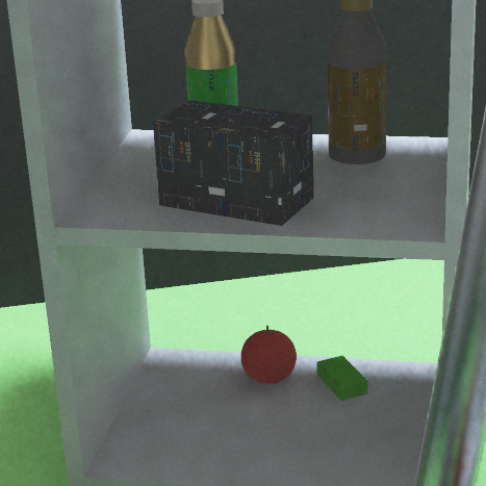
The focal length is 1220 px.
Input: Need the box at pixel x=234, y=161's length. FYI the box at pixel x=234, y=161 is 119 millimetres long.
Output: 119 millimetres
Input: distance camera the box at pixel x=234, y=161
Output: approximately 881 millimetres
